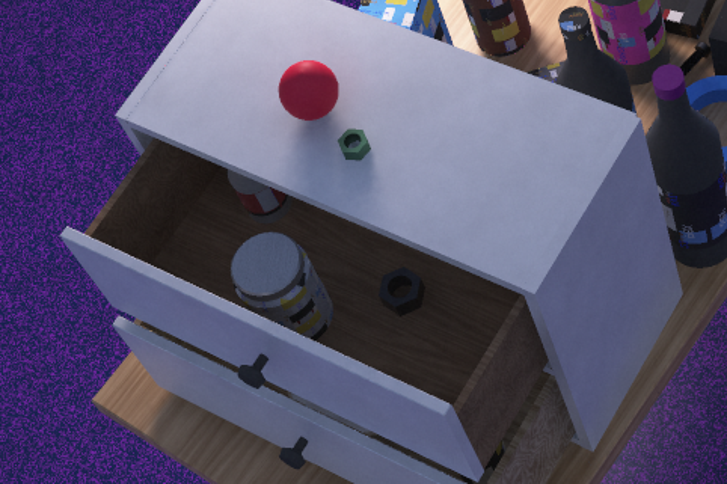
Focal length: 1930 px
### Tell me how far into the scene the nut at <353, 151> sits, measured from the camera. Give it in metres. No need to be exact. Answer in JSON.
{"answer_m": 1.8}

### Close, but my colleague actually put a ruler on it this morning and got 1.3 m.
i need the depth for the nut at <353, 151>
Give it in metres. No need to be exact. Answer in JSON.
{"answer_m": 1.3}

